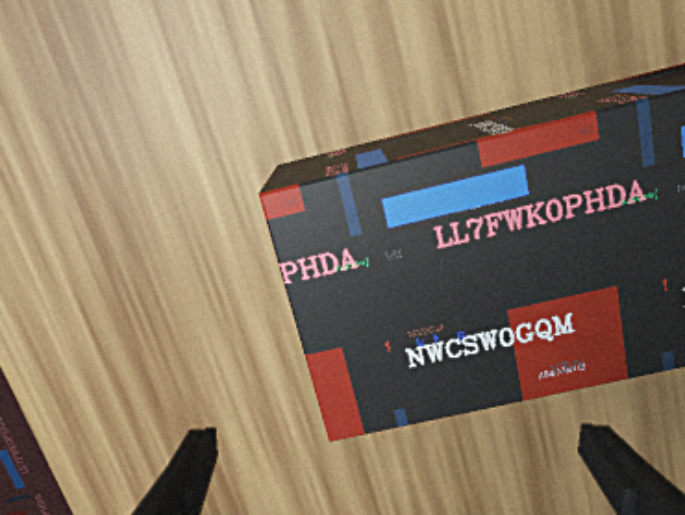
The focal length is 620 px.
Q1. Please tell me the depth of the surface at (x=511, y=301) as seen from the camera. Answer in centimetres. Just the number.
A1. 17.5

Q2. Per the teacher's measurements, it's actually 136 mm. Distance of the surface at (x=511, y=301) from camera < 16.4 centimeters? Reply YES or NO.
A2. YES.

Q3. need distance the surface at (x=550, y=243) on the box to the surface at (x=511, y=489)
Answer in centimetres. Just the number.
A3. 10.6

